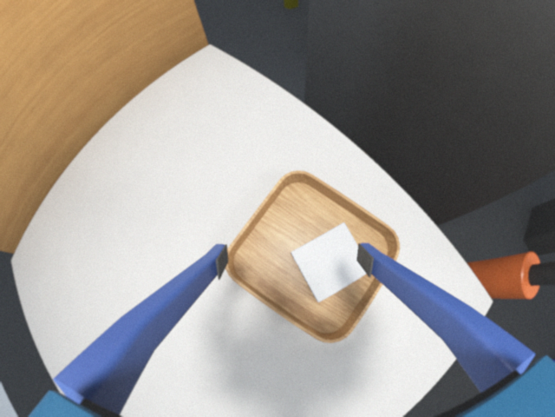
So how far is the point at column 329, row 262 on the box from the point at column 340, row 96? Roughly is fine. 0.7 m.
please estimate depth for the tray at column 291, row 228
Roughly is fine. 0.29 m.
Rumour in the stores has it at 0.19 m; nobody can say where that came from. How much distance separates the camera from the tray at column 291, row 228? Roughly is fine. 0.29 m.
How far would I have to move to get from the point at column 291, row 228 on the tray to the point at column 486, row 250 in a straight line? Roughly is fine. 1.47 m.
